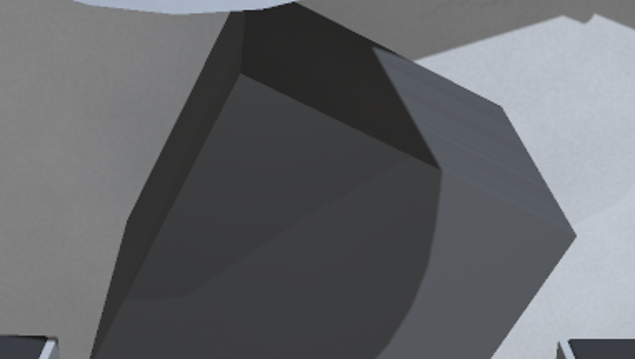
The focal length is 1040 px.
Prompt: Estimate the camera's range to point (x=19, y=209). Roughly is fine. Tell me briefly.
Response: Depth: 20 centimetres.

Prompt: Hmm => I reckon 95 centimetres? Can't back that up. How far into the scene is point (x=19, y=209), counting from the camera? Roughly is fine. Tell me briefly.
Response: Roughly 20 centimetres.

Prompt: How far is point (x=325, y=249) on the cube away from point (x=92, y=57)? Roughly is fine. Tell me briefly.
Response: They're about 7 centimetres apart.

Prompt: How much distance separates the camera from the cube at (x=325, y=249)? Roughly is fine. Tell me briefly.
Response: Estimated at 15 centimetres.

